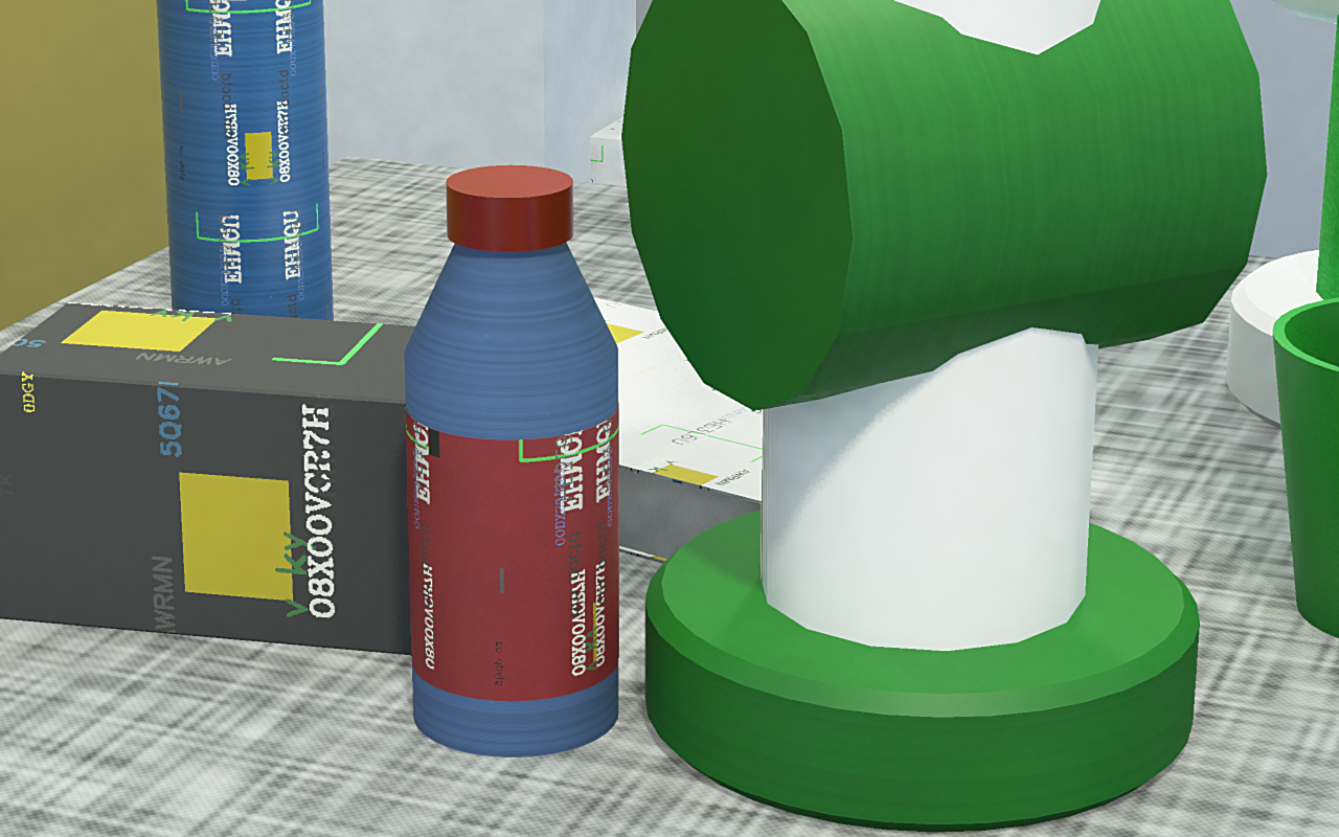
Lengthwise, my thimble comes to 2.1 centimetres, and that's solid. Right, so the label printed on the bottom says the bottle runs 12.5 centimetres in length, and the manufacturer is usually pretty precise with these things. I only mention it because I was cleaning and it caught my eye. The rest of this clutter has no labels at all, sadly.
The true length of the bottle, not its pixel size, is 12.5 centimetres.
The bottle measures 4.4 centimetres across.
